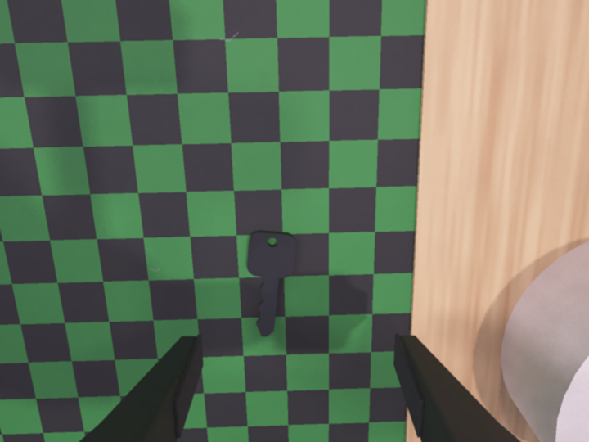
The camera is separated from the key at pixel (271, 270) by 0.211 metres.
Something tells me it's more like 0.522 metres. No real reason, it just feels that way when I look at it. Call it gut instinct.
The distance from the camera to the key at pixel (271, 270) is 0.211 metres.
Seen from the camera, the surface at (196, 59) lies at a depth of 0.188 metres.
